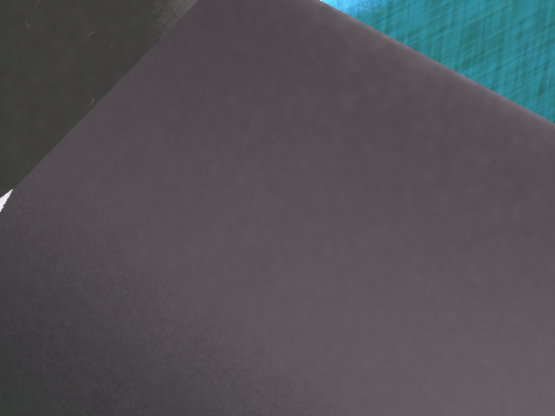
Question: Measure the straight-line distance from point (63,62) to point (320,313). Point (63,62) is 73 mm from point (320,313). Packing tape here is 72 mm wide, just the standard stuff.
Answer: 73 mm

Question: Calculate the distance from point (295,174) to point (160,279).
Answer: Approximately 21 mm

